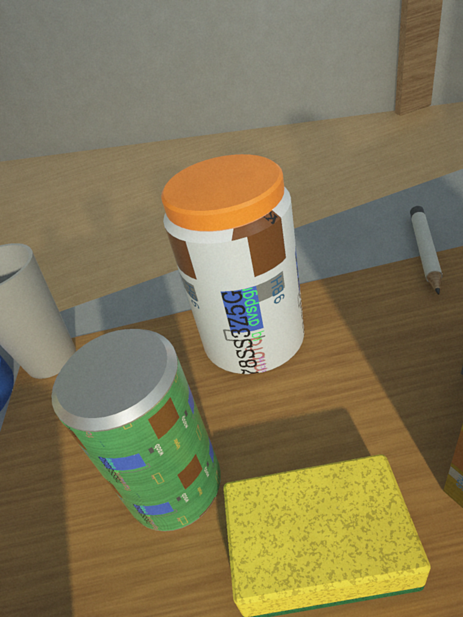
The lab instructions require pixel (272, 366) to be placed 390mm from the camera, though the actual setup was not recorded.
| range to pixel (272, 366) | 353mm |
